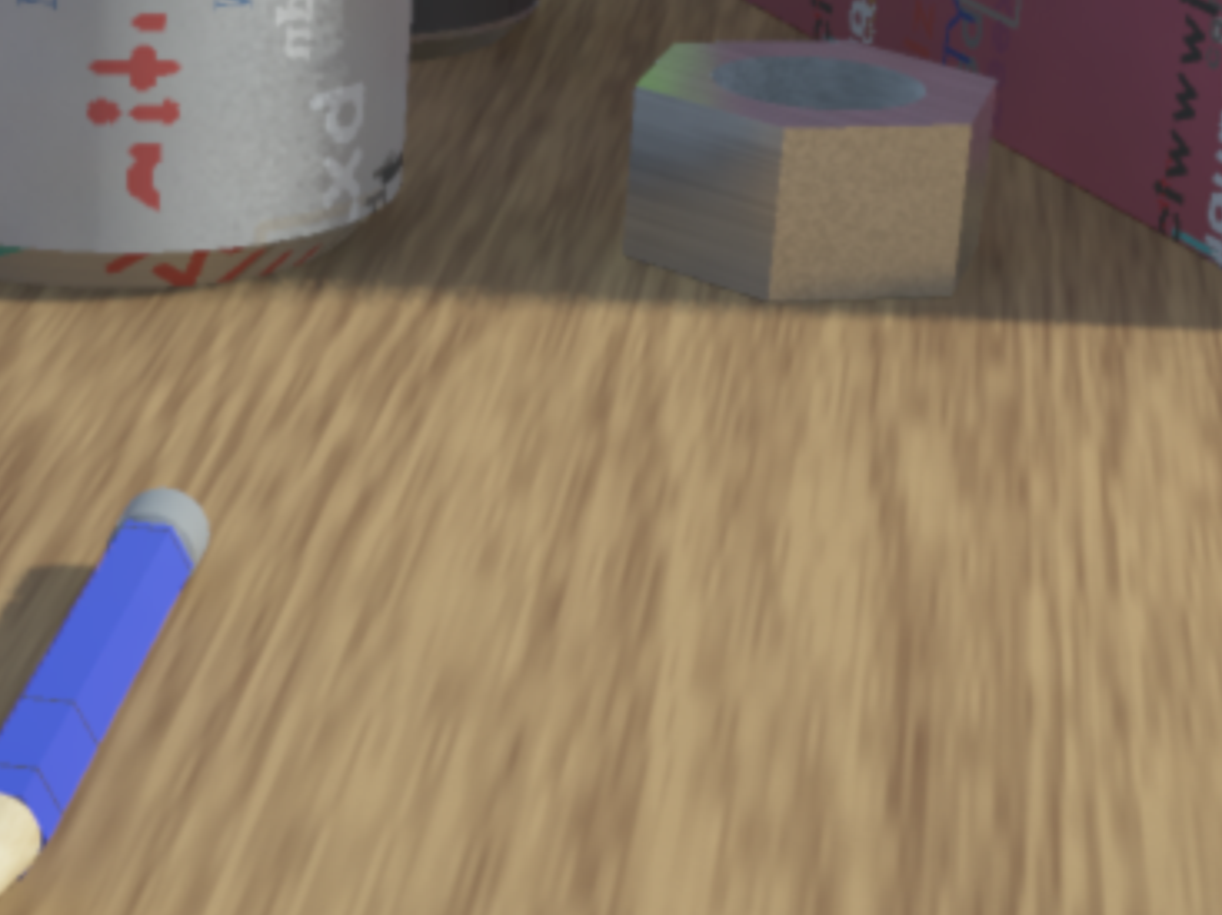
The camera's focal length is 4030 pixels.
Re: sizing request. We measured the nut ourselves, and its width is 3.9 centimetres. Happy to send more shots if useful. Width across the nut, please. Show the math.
True size ~ 3.9 cm, as given
So the width is 3.9 cm.
